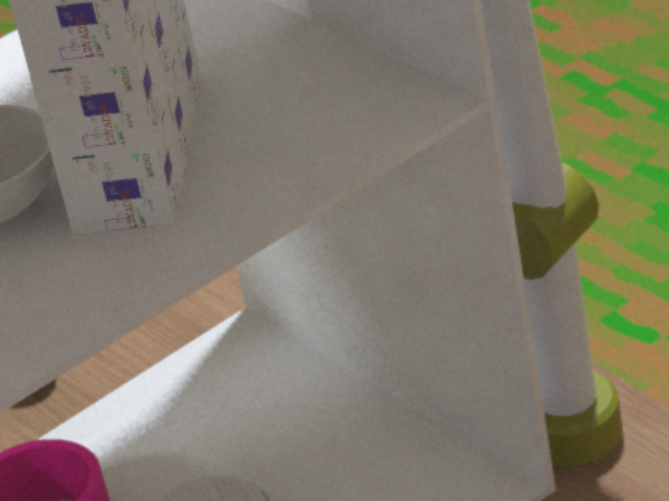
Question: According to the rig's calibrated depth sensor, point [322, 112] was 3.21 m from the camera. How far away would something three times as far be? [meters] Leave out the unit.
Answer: 9.63

